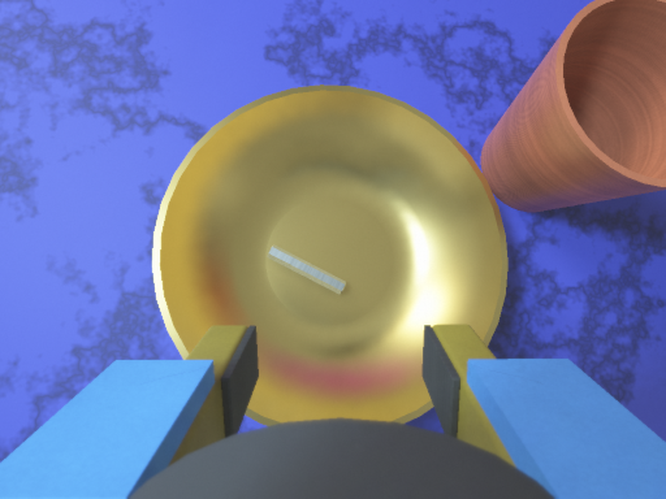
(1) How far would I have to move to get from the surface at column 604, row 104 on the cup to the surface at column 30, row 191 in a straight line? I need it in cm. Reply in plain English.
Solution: They're about 30.2 centimetres apart.
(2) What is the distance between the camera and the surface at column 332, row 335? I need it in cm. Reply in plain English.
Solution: I'd say 21.3 centimetres.
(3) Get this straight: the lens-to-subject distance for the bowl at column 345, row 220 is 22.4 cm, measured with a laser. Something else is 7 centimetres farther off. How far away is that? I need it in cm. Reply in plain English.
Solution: That comes to 29.4 centimetres.
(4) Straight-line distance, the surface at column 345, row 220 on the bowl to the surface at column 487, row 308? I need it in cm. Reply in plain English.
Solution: 8.5 centimetres
